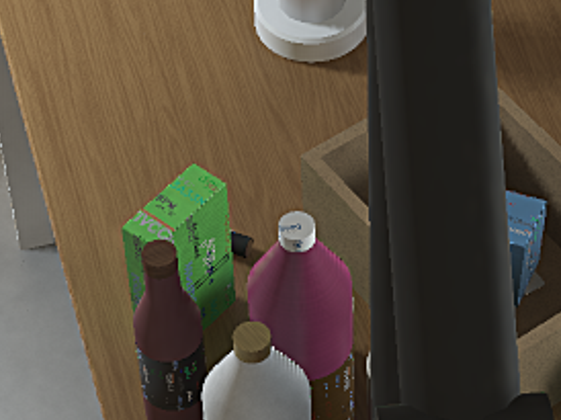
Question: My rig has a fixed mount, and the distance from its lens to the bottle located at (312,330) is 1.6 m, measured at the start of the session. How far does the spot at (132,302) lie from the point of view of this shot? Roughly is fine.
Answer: 1.8 m.

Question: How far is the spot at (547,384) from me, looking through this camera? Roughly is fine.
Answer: 1.7 m.

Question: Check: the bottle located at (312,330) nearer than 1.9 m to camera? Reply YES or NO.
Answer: YES.

